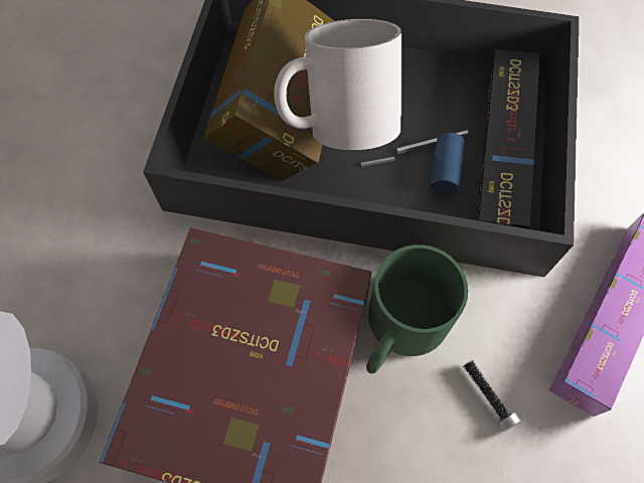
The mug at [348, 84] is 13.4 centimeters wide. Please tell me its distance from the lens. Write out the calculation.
True span ≈ 13.4 cm (as stated)
Edge pixels: (276, 84), (399, 84)
Span in the image = 399 − 276 = 123 px
Focal length ≈ 620 px
Depth = focal length × true span / span in the image = 620 × 13.4 / 123 = 67.5 cm
